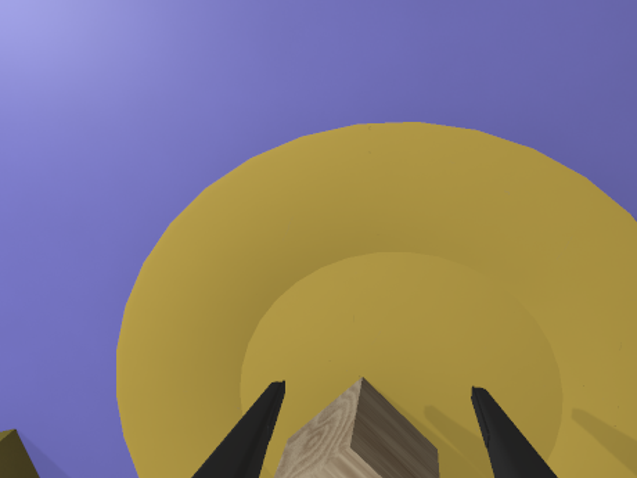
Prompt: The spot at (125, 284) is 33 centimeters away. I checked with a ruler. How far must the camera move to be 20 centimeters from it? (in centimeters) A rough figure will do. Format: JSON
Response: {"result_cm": 13}

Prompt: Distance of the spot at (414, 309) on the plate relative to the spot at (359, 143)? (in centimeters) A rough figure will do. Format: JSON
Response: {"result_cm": 10}

